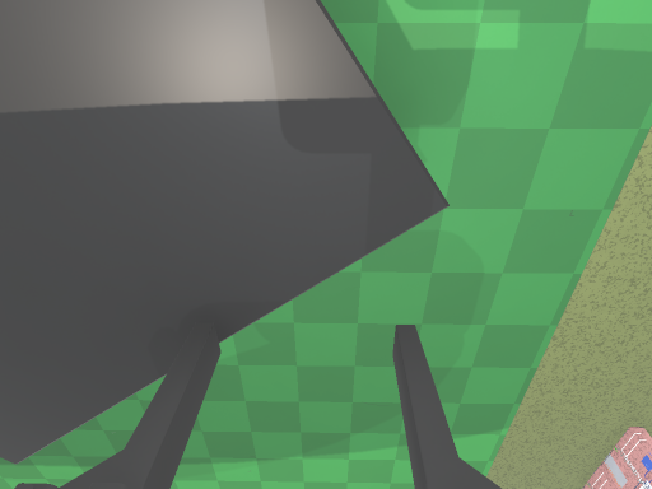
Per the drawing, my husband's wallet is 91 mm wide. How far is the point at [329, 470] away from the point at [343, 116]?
285 mm.

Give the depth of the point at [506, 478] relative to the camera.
1592 mm.

